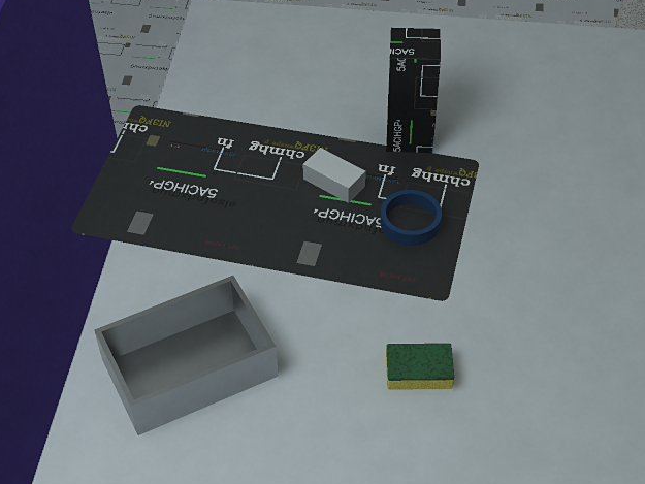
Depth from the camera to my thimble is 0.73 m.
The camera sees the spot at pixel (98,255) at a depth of 2.39 m.
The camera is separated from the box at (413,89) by 1.76 m.
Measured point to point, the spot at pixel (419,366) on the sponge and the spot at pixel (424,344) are 0.04 m apart.
